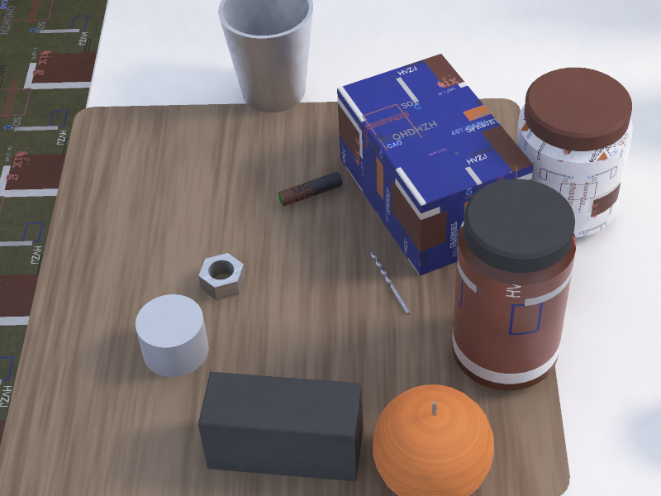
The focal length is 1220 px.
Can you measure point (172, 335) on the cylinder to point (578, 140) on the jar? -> 27 cm
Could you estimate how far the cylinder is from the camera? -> 72.6 cm
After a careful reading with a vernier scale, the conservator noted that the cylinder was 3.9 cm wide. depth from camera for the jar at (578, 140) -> 72.8 cm
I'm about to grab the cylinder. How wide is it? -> 3.9 cm
